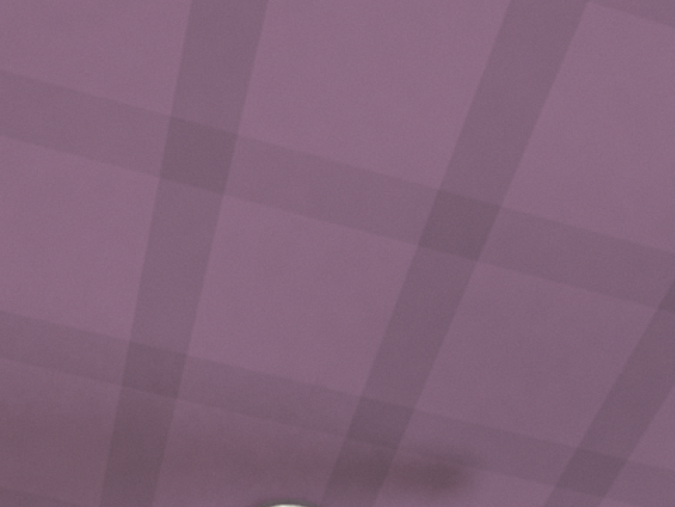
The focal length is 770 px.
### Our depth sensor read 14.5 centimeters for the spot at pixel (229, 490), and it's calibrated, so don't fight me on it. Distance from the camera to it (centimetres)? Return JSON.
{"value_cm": 14.5}

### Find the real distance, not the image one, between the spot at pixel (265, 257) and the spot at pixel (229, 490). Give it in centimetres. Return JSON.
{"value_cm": 5.1}

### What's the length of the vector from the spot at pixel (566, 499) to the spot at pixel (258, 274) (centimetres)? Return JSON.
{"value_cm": 7.4}

